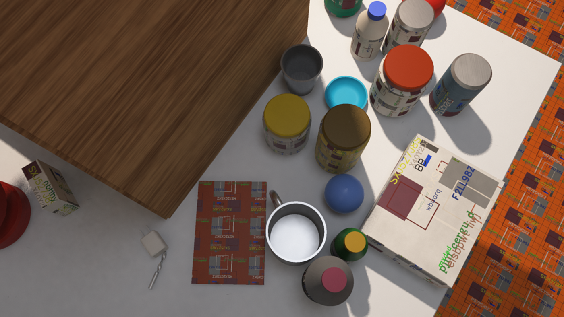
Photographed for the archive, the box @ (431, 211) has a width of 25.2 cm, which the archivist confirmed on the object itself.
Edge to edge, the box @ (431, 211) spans 25.2 cm.
